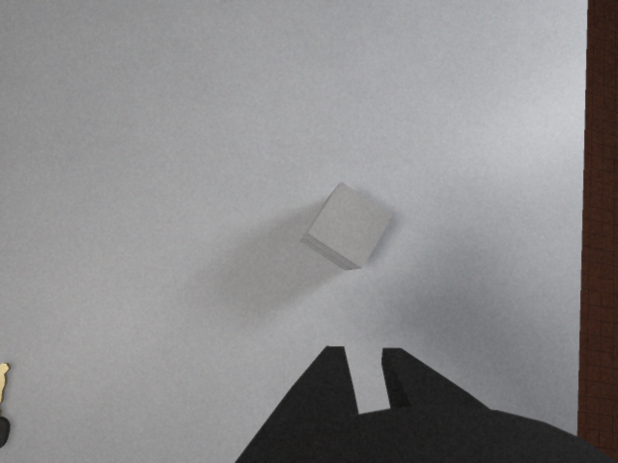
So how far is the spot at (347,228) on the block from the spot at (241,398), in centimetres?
13.6cm

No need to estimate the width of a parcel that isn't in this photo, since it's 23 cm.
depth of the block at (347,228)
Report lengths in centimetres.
21.7cm

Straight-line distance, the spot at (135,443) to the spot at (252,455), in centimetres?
20.8cm

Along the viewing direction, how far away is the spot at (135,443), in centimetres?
21.7cm

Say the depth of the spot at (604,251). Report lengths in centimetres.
114.2cm

